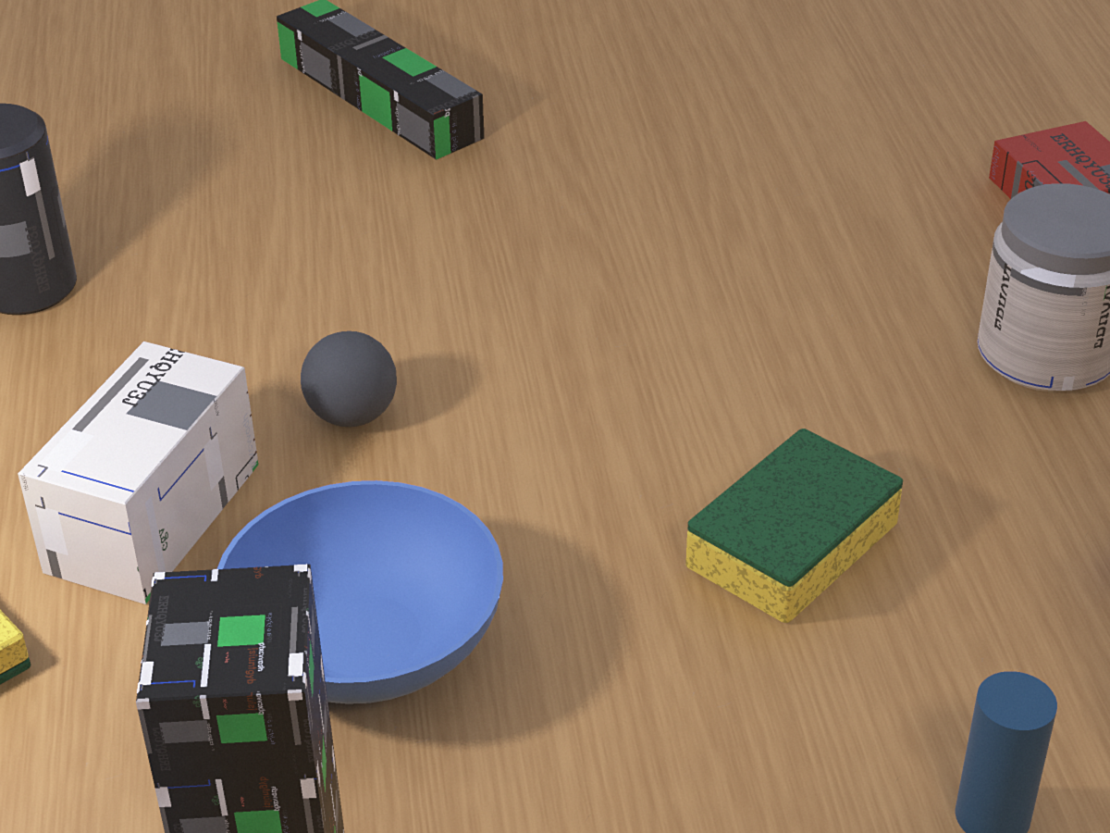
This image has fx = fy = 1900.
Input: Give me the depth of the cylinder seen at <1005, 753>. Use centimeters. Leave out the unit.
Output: 85
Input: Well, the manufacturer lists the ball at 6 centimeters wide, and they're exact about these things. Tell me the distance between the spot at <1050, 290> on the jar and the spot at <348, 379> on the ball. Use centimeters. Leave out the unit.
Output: 44
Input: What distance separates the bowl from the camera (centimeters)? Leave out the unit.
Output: 111
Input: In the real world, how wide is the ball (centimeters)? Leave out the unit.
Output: 6
